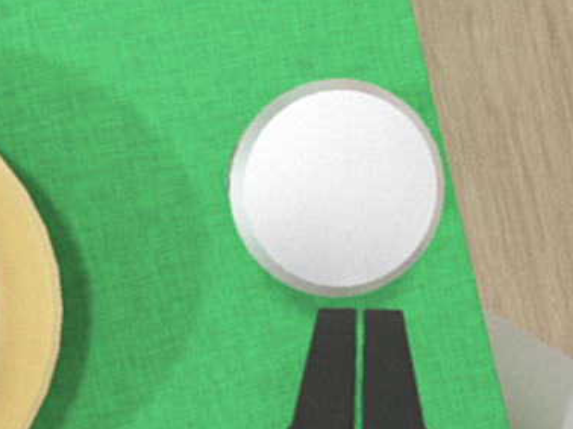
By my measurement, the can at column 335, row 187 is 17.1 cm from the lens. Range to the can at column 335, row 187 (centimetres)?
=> 17.1 cm.
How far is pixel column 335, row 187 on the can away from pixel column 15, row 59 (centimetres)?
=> 18 cm.
